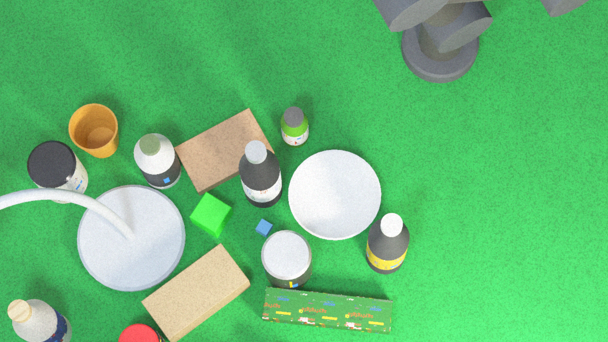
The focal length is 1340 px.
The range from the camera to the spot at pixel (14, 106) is 2.13 meters.
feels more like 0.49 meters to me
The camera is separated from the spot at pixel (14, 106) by 2.13 meters.
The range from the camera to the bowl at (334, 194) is 2.08 meters.
